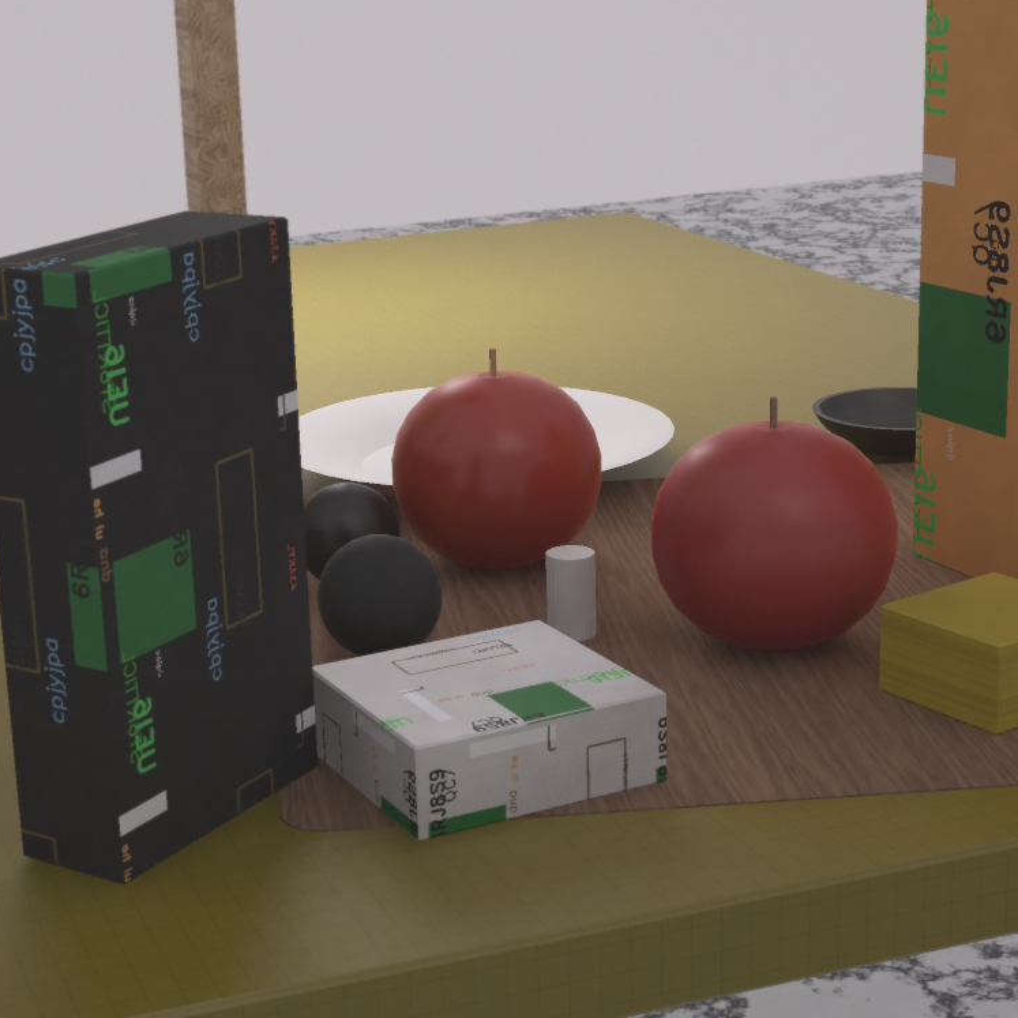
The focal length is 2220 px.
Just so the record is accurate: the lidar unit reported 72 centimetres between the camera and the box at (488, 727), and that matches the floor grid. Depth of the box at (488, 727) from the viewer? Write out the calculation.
Distance ≈ 72.0 cm (from the question)
There's nothing to calculate: the depth is 72.0 cm.
